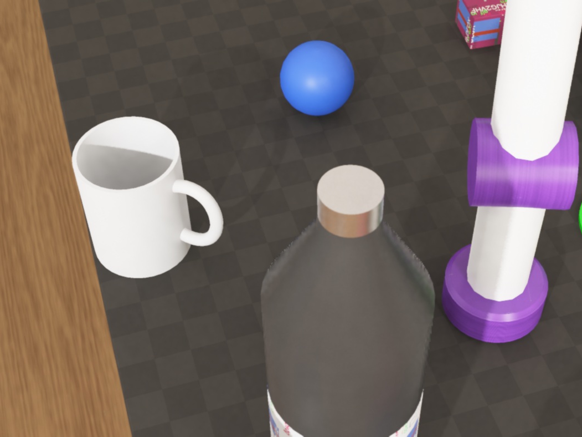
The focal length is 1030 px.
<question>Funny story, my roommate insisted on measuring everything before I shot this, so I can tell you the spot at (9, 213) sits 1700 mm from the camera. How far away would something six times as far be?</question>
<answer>10200 mm</answer>
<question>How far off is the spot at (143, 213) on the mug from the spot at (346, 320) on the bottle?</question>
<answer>about 261 mm</answer>
